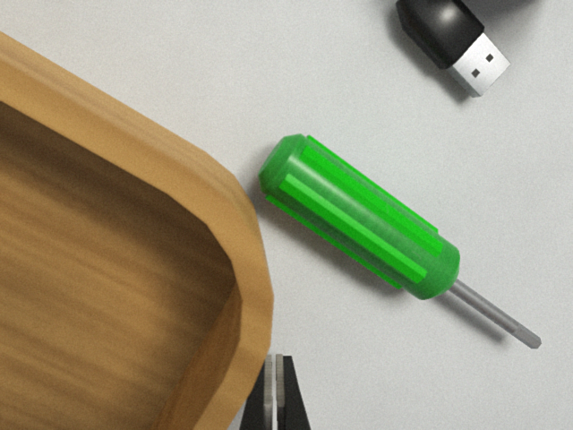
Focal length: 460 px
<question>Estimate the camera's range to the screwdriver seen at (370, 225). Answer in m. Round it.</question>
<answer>Along the camera's viewing axis, the screwdriver seen at (370, 225) is 0.11m out.</answer>
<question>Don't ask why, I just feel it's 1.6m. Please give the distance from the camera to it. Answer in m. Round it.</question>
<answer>The z-distance from the camera to the screwdriver seen at (370, 225) is 0.11m.</answer>
